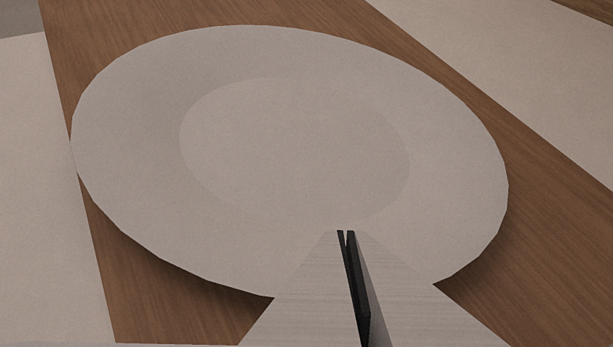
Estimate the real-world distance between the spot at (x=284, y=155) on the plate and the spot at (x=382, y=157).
5.4 centimeters
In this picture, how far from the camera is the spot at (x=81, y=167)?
18.2 centimeters
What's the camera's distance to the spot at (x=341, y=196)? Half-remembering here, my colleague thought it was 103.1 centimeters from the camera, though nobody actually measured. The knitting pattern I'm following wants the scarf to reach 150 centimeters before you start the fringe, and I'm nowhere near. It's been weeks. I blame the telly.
21.4 centimeters
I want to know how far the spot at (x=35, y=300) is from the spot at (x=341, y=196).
12.9 centimeters
